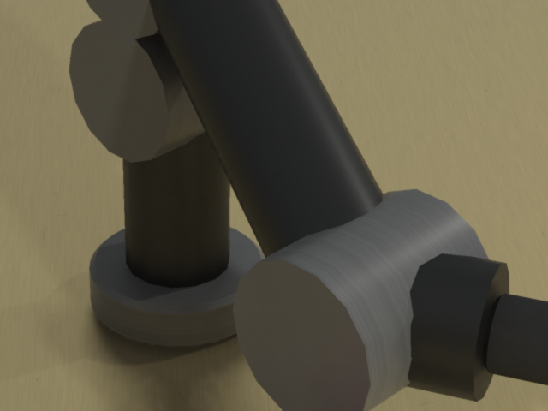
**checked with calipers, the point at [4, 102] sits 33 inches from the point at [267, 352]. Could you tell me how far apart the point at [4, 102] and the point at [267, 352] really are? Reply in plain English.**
I get 33 inches.

